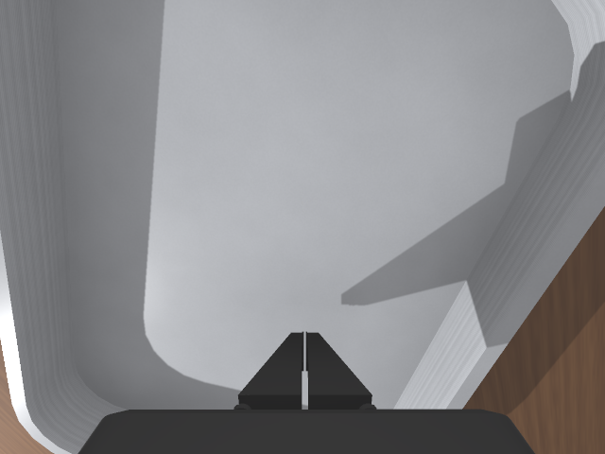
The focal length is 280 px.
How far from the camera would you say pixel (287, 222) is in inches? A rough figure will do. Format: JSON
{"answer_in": 5}
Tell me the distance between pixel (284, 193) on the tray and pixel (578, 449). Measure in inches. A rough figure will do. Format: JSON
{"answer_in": 9}
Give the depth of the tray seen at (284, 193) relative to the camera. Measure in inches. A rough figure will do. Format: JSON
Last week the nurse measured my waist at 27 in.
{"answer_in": 5}
